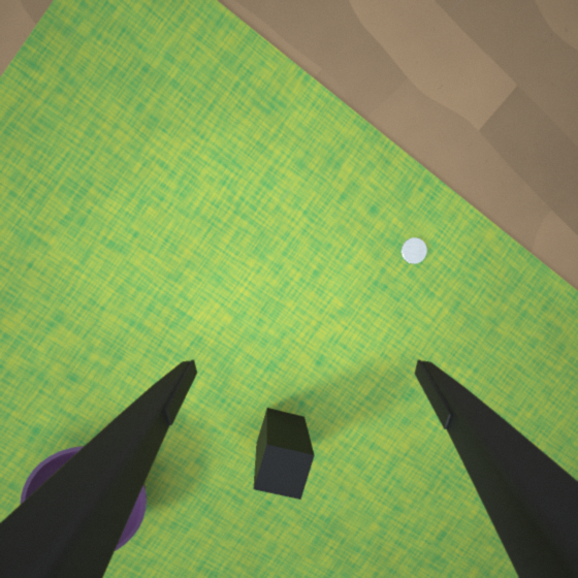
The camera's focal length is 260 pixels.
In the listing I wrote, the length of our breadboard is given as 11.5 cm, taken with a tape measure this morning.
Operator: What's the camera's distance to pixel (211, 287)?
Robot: 20.3 cm.
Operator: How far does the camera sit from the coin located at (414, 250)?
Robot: 21.3 cm.
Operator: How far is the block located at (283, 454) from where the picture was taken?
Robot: 16.8 cm.
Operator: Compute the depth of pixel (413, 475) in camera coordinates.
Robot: 22.7 cm.
